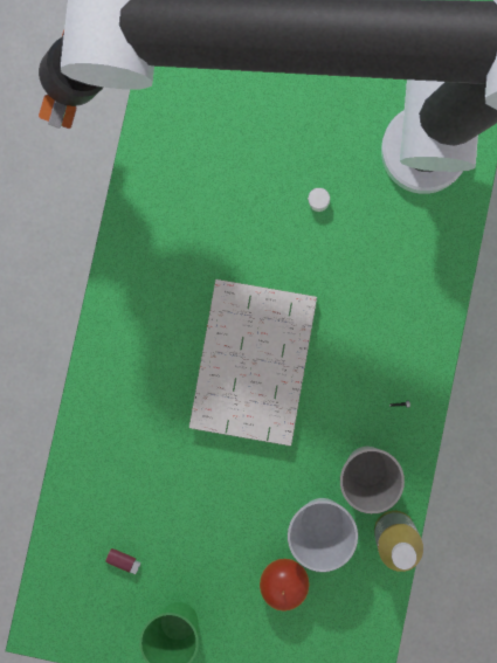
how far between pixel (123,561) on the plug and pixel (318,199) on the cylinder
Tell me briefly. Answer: It's about 57.2 centimeters.
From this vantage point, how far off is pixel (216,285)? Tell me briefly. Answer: Roughly 123.7 centimeters.
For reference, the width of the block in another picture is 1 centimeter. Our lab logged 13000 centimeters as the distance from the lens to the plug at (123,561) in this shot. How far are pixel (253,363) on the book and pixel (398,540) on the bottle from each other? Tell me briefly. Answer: It's about 30.7 centimeters.
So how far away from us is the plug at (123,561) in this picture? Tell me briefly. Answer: It looks closer to 126.1 centimeters, so I'd double-check that 13000 centimeters.
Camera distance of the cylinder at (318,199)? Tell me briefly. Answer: The depth is 122.4 centimeters.
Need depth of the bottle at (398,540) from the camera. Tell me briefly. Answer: The bottle at (398,540) sits about 113.3 centimeters away.
